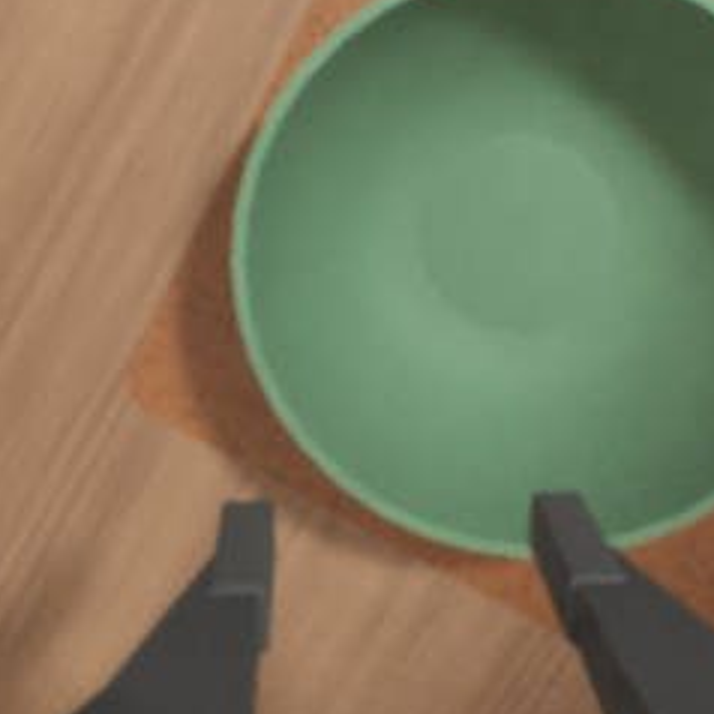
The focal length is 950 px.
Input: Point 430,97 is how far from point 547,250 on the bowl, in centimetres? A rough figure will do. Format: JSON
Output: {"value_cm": 5}
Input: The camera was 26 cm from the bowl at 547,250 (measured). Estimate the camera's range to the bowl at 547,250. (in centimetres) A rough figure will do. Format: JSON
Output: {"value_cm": 26}
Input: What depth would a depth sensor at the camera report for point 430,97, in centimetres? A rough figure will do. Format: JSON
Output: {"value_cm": 24}
